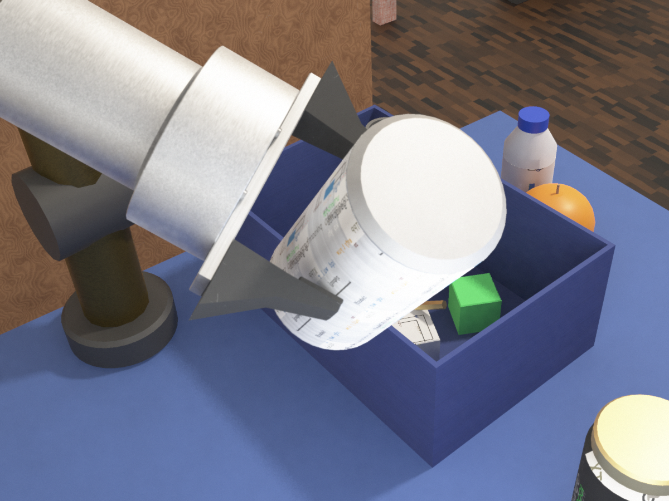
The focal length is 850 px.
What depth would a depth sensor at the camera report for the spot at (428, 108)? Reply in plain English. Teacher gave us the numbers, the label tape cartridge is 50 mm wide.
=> Approximately 2479 mm.
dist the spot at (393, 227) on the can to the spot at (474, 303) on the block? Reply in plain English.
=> About 468 mm, straight-line.
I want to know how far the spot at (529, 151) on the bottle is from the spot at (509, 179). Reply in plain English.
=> ~42 mm
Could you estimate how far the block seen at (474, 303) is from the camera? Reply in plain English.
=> Maybe 757 mm.
